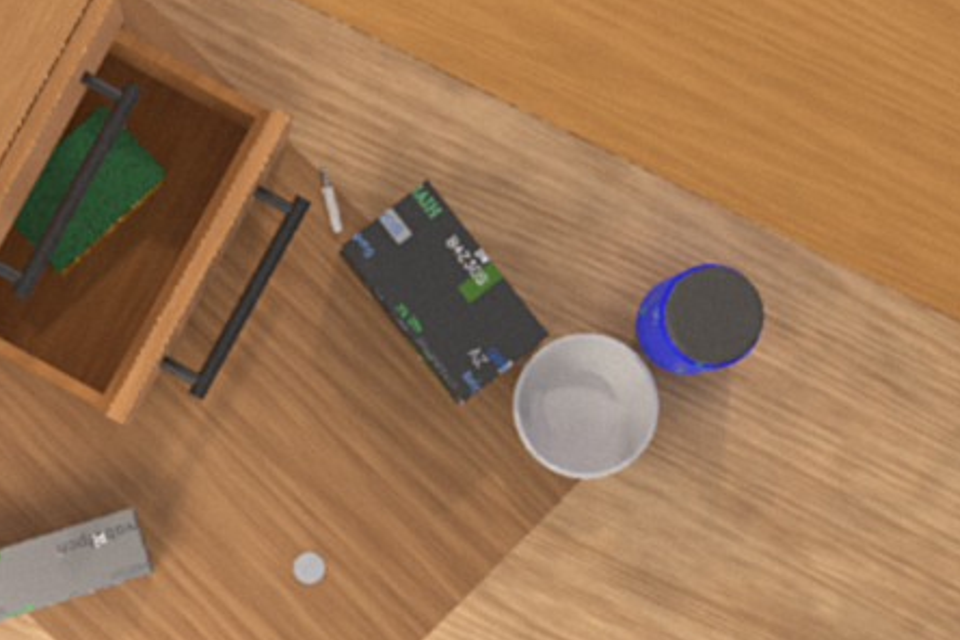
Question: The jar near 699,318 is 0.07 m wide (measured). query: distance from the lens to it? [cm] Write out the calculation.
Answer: Physical size = 7.0 cm (your figure)
Opposite edges: (683, 270), (716, 369)
Apparent size = √((716 − 683)² + (369 − 270)²) = 104 px
Focal length ≈ 3310 px
Depth = focal length × physical size / apparent size = 3310 × 7.0 / 104 = 222.8 cm
